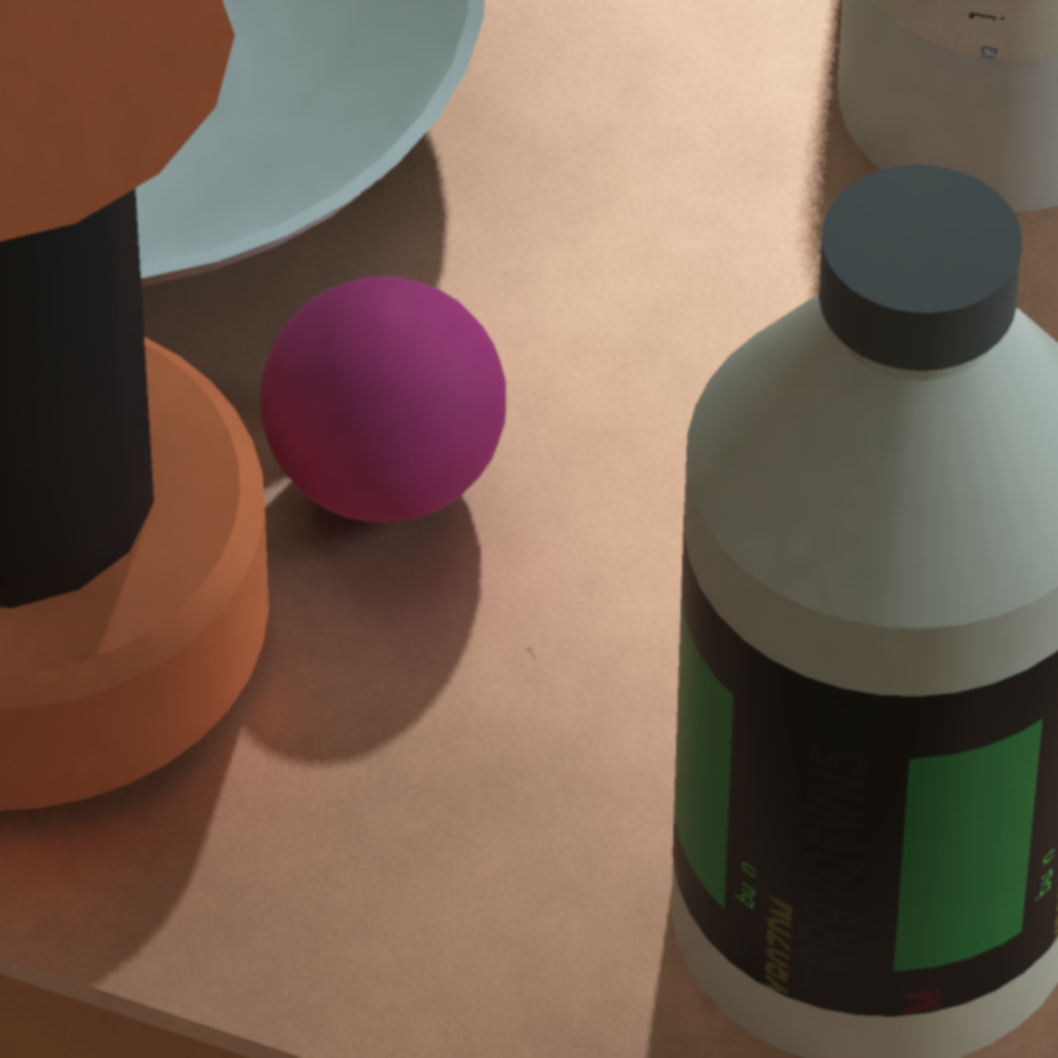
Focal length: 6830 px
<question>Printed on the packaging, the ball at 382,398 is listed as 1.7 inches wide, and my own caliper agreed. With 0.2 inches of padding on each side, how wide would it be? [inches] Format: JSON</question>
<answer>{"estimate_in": 2.1}</answer>
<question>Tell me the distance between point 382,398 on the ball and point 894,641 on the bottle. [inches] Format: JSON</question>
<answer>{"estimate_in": 6.3}</answer>
